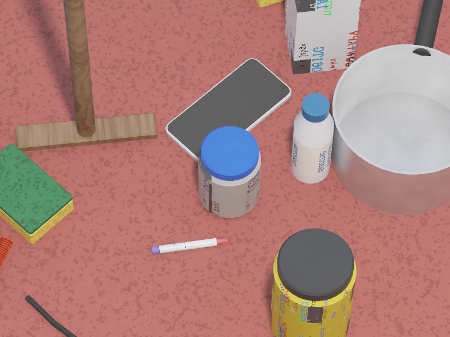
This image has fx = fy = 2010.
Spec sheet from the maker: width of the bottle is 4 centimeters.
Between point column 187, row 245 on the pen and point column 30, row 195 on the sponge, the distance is 17 centimeters.
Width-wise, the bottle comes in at 4 centimeters.
